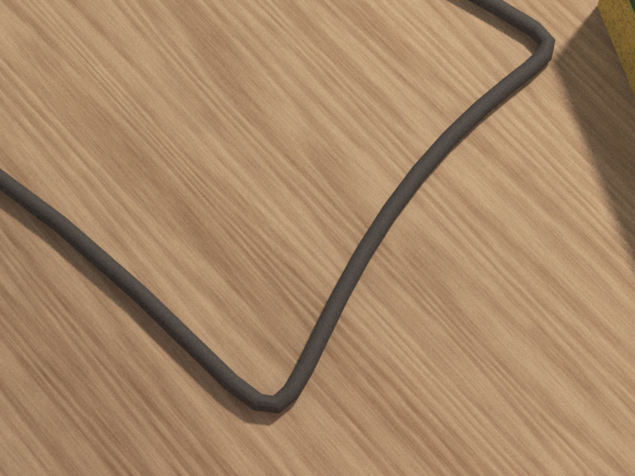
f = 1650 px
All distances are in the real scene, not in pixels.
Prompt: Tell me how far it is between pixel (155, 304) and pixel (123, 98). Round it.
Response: about 8 centimeters

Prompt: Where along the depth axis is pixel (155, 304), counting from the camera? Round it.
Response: about 56 centimeters

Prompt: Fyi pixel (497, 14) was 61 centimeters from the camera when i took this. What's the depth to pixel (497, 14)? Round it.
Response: 61 centimeters

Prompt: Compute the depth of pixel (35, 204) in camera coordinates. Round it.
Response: about 57 centimeters

